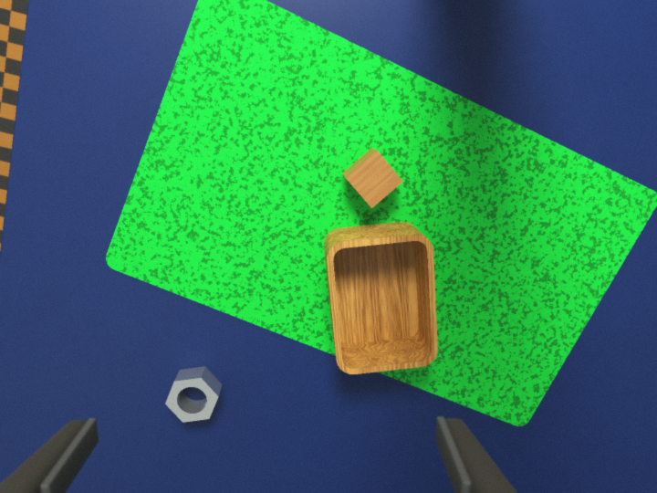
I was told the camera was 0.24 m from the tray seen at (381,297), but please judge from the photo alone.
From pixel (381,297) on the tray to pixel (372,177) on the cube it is 0.108 m.
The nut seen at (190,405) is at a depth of 0.435 m.
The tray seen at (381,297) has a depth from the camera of 0.427 m.
